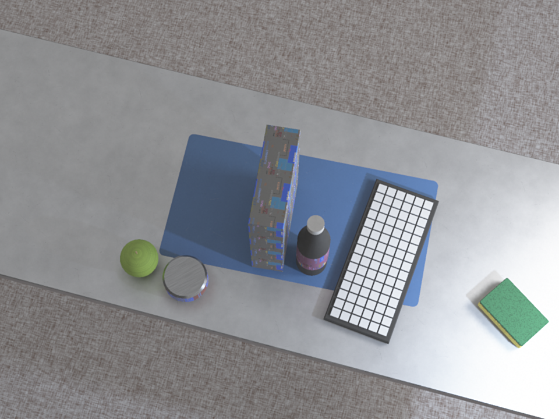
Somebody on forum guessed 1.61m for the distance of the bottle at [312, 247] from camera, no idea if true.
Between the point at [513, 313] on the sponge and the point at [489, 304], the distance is 0.05m.
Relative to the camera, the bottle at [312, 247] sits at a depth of 1.74m.
